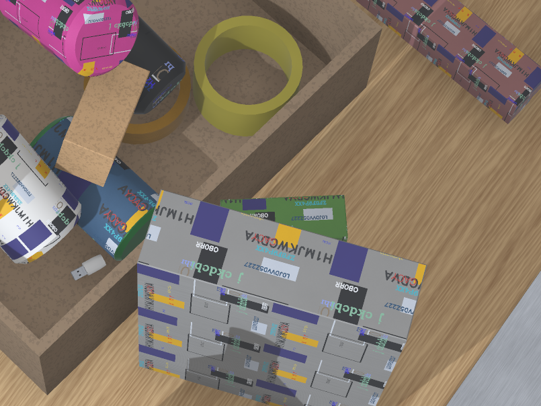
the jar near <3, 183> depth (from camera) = 4.8 feet
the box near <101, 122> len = 0.3 feet
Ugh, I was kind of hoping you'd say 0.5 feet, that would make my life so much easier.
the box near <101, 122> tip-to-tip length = 0.3 feet
